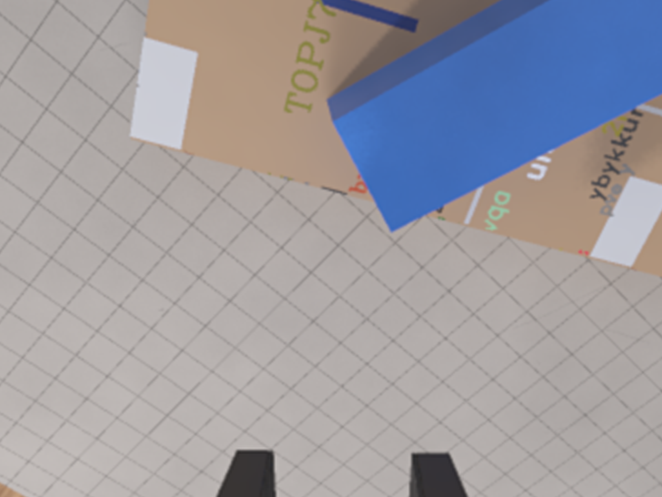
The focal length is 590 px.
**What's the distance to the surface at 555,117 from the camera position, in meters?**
0.137 m.

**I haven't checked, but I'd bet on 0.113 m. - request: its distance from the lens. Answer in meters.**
0.137 m.

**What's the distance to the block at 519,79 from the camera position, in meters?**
0.134 m.

